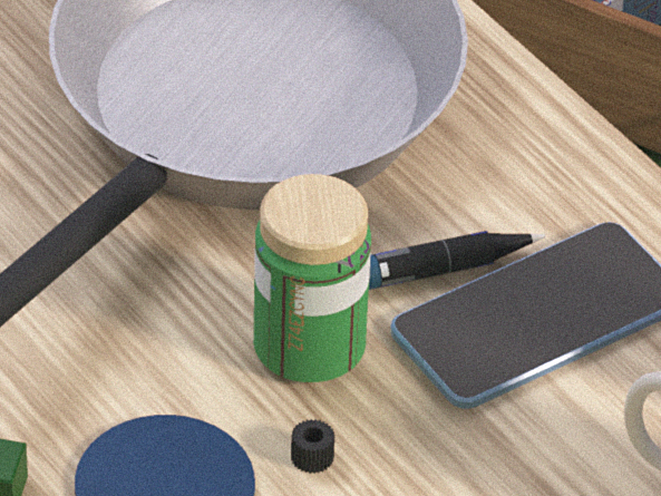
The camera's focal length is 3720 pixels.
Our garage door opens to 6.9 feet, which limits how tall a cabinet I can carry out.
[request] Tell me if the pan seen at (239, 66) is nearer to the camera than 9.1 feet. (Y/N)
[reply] Y
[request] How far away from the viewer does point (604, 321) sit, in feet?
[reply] 6.7 feet
